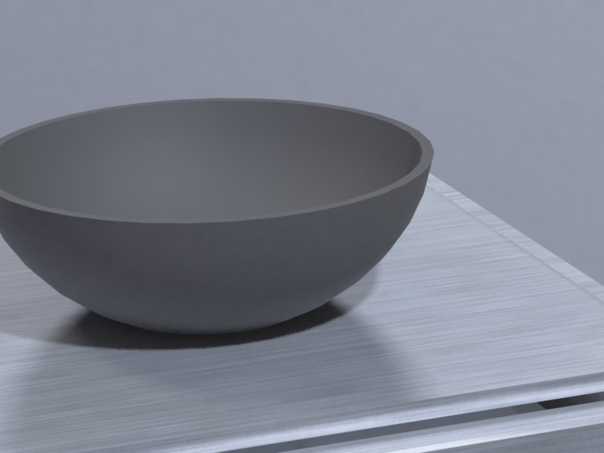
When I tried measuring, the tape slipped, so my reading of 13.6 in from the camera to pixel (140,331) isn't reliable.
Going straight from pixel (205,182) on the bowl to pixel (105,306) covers 3.4 in.
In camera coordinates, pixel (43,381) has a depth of 26.9 in.
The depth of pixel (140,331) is 28.2 in.
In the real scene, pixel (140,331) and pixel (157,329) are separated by 0.3 in, point to point.
